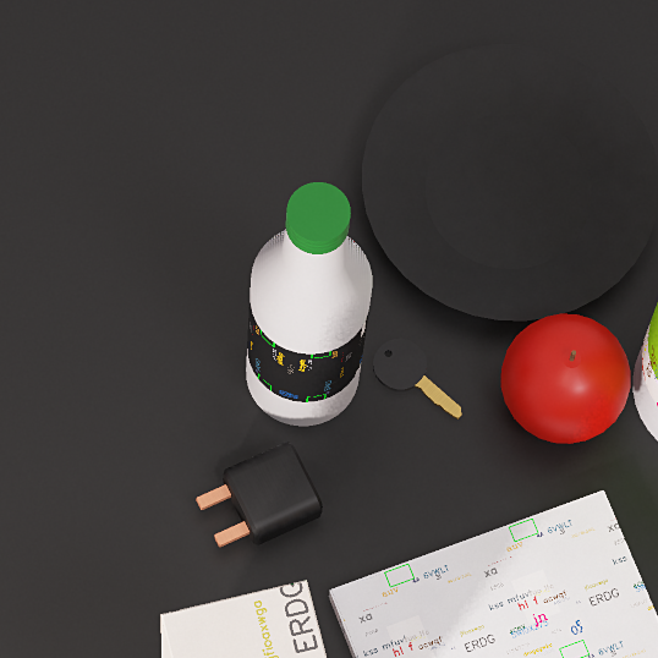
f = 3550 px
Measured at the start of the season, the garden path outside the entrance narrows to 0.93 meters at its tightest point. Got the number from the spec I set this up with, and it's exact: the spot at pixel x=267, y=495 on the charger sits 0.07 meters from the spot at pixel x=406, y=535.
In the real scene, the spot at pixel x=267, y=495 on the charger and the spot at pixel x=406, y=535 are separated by 0.07 meters, point to point.
